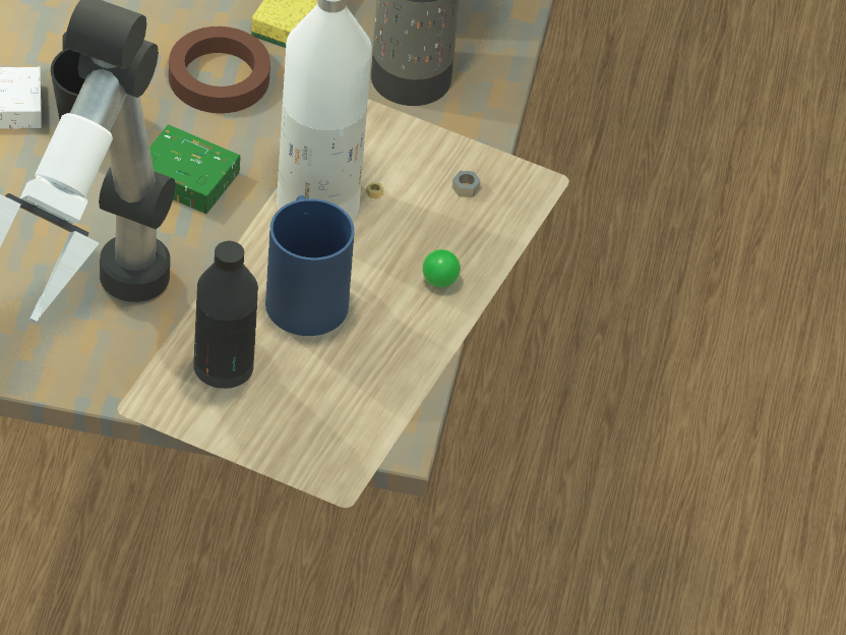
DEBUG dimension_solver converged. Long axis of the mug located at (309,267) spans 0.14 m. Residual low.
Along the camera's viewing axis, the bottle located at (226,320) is 5 m out.
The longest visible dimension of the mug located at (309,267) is 0.14 m.
